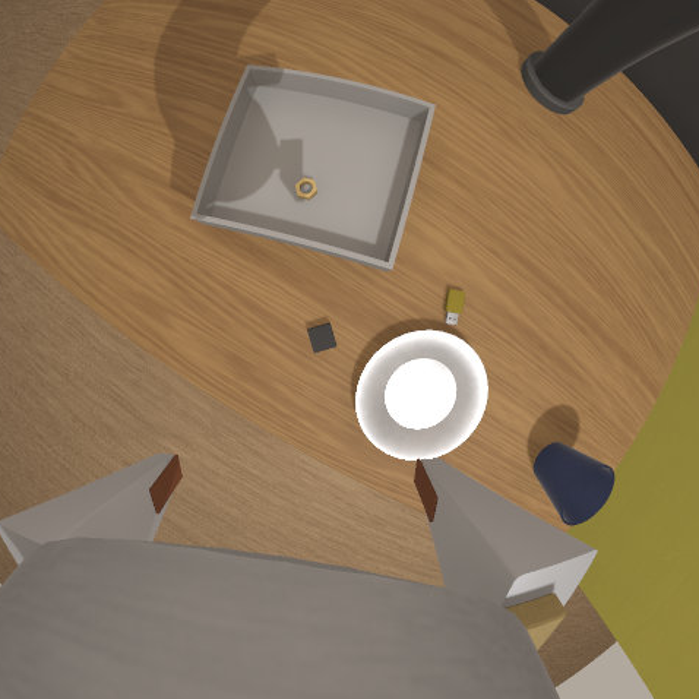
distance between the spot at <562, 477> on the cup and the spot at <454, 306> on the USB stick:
229 mm
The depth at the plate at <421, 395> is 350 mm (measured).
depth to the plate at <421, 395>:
350 mm
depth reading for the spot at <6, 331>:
1133 mm
